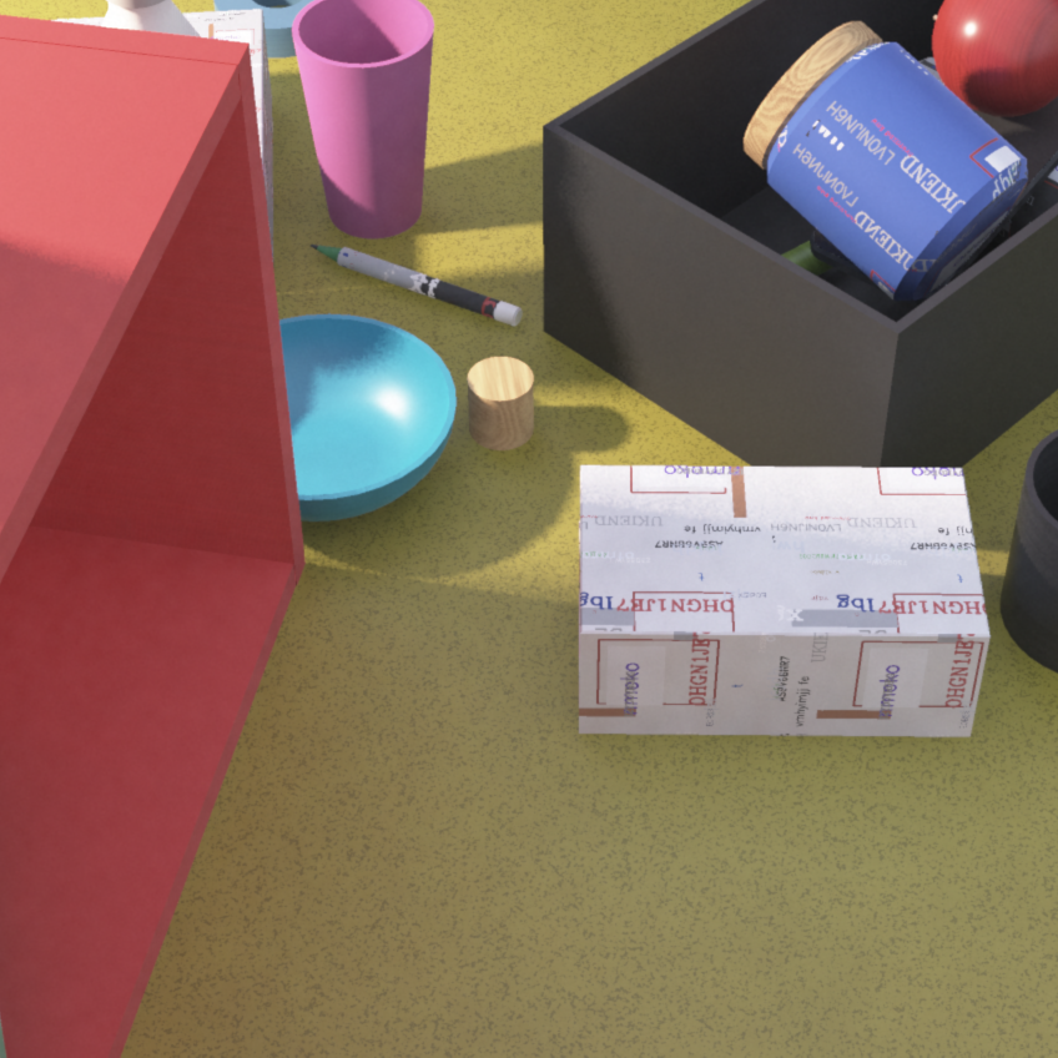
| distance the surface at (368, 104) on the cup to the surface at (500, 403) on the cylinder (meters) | 0.169 |
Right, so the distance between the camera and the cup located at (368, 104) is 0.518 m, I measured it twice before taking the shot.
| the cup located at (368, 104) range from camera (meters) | 0.518 |
